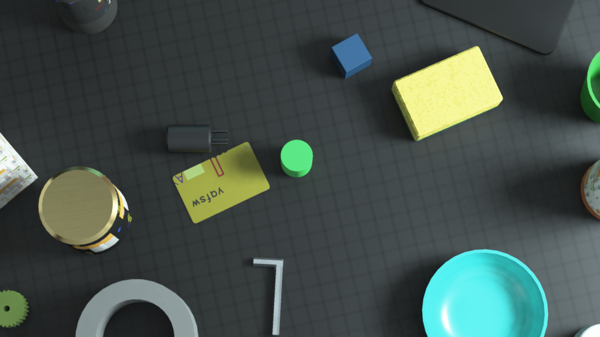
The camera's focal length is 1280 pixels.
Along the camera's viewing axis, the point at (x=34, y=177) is 1291 mm out.
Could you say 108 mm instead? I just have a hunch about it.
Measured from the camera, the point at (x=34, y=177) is 1291 mm away.
